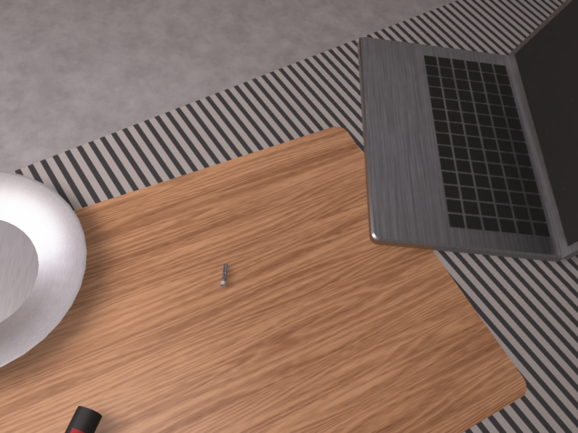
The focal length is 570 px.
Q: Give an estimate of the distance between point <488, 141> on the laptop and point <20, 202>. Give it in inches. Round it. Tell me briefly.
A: Around 20 in.
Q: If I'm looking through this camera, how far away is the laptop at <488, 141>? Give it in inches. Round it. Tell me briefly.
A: About 27 in.
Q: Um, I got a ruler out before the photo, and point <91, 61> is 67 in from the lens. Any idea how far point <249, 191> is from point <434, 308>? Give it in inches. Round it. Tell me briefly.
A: 9 in
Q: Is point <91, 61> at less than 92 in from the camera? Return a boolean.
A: true
